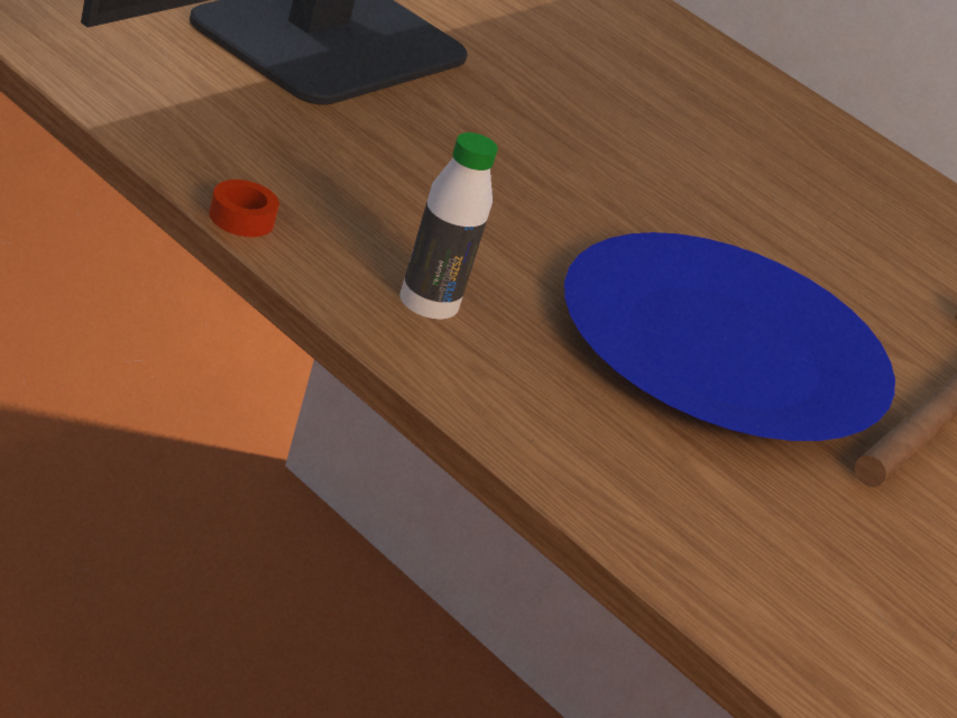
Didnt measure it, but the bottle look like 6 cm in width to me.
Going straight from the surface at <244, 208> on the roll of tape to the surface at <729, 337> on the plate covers 39 cm.
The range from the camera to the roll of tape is 147 cm.
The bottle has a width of 4 cm.
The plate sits 155 cm from the camera.
